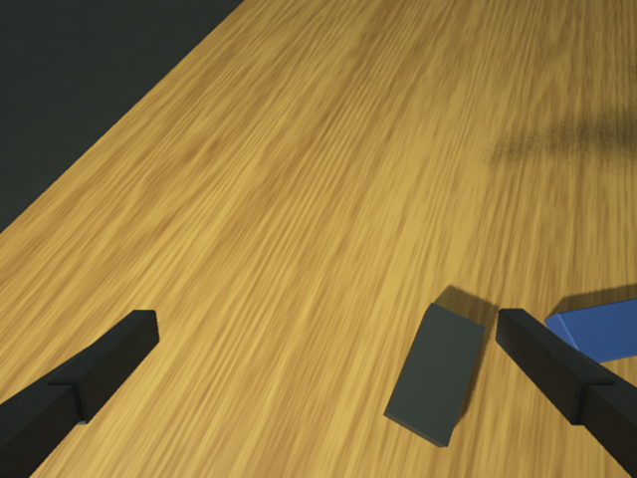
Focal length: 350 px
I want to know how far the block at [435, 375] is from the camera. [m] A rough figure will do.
0.26 meters
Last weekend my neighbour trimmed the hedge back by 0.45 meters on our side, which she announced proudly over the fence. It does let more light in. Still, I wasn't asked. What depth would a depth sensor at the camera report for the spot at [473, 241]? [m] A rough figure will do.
0.34 meters
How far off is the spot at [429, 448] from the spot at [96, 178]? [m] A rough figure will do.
0.42 meters
